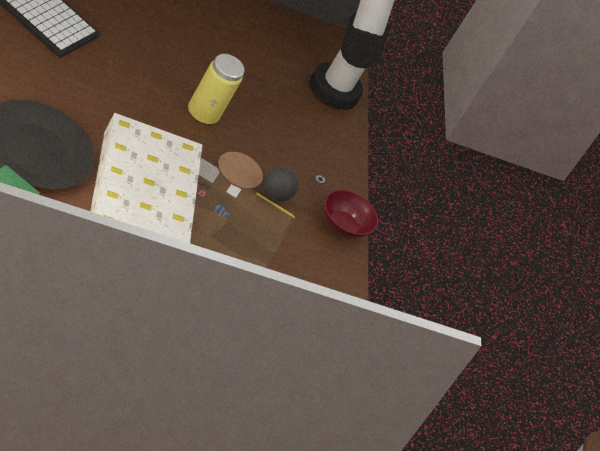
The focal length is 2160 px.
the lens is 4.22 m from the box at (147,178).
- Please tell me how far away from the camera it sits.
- The depth is 4.22 m.
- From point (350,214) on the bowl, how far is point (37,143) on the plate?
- It comes to 0.68 m.
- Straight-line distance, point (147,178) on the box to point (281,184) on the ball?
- Straight line: 0.3 m.
